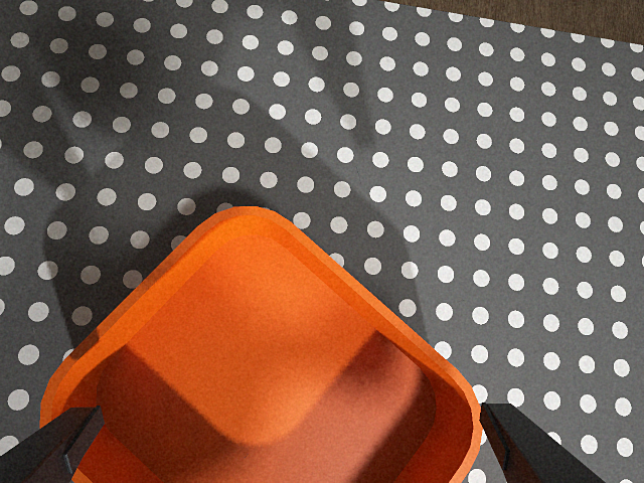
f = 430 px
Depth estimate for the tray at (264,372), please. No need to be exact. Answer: 6 inches.
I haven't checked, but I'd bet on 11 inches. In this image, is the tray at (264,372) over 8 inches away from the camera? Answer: No.
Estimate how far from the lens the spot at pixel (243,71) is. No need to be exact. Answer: 8 inches.
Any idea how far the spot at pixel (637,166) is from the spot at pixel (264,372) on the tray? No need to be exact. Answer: 8 inches.
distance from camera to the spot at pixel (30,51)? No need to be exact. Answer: 7 inches.
